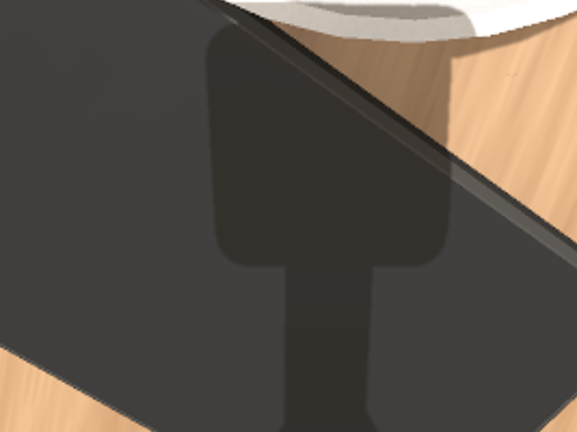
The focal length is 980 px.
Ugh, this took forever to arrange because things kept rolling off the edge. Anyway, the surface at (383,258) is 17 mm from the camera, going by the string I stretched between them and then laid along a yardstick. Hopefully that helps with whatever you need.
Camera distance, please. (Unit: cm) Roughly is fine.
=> About 17 cm, going by the photo. Is 17 mm a typo?
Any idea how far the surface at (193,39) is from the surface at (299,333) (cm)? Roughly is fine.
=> approximately 6 cm
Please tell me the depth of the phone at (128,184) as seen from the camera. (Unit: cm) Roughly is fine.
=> approximately 16 cm
